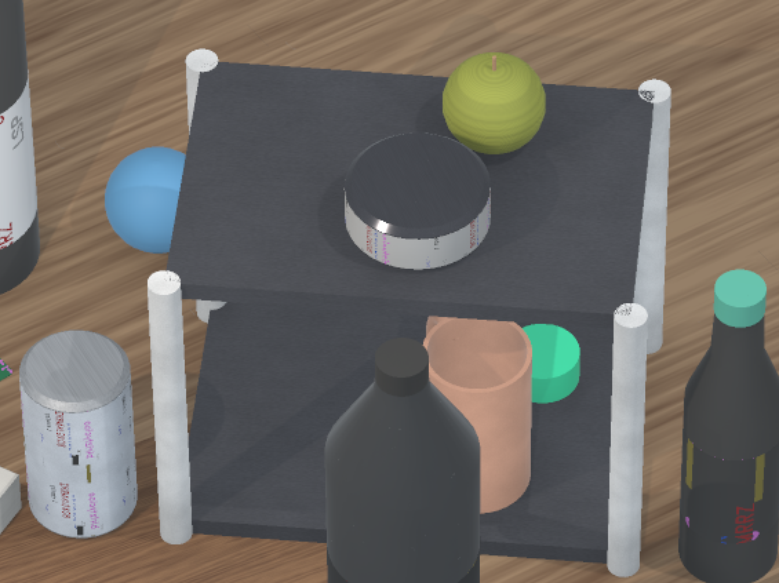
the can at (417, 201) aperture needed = 0.08 meters.
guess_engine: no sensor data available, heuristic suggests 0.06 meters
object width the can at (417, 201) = 0.08 meters.
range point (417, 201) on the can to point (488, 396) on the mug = 0.15 meters.
